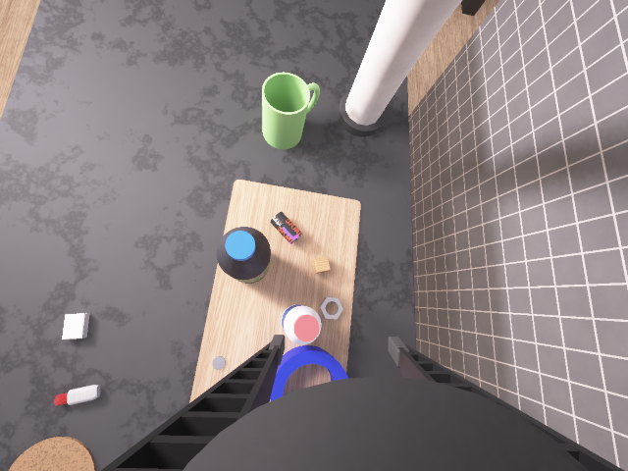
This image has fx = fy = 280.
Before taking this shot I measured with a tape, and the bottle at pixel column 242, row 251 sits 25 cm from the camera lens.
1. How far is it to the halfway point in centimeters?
12.5 cm
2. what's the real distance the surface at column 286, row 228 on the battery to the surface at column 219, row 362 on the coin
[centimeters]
19.1 cm
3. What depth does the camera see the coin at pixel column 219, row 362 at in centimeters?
35.3 cm
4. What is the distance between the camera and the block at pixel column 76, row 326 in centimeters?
32.9 cm
